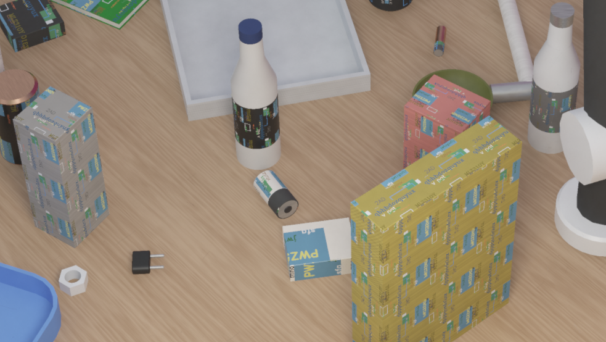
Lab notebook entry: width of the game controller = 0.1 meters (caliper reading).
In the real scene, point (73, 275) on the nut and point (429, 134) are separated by 0.5 meters, point to point.
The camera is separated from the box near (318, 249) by 2.3 meters.
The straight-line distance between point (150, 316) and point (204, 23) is 0.5 meters.
